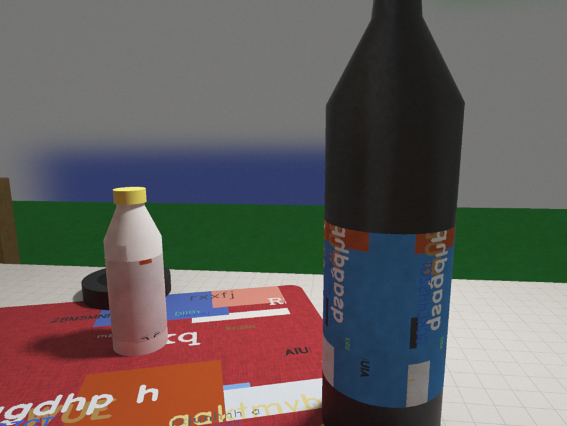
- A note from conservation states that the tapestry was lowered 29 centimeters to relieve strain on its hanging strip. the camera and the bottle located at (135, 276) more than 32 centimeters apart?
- Yes
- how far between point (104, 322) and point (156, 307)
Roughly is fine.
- Measured point to point, point (104, 322) and point (156, 307) are 11 centimeters apart.
